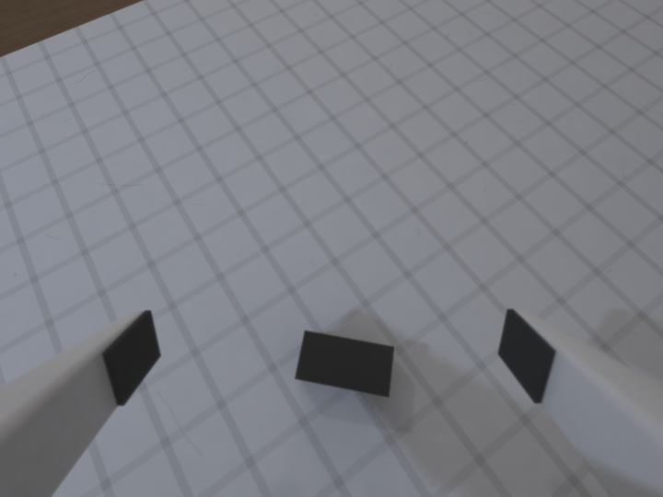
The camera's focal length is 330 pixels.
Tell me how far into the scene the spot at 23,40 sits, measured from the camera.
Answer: 126.4 cm
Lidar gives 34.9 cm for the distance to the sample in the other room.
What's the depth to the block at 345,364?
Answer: 14 cm
